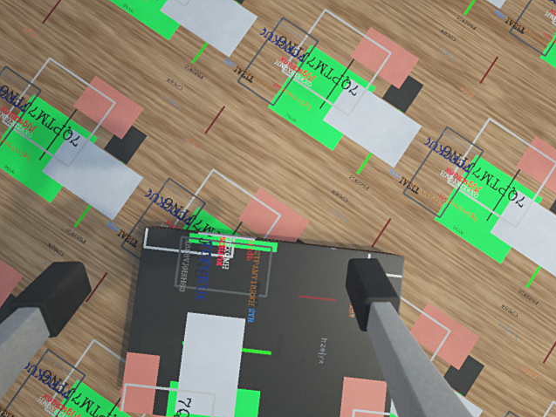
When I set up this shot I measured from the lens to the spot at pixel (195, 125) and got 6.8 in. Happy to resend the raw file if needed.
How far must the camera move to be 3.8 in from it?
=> 3 in
